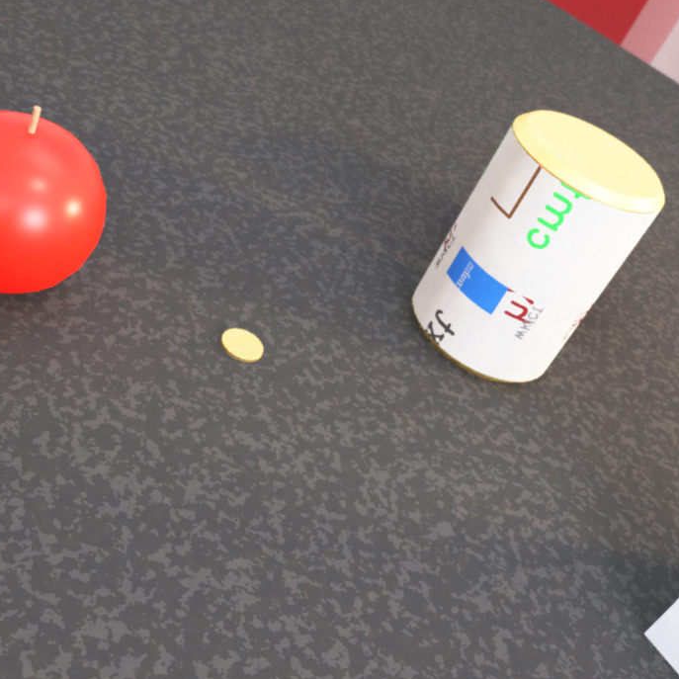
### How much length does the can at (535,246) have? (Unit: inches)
4.9 inches

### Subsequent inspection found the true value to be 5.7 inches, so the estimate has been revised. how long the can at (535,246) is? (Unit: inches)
5.7 inches

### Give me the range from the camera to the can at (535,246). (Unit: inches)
19.9 inches

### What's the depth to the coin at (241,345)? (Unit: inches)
19.5 inches

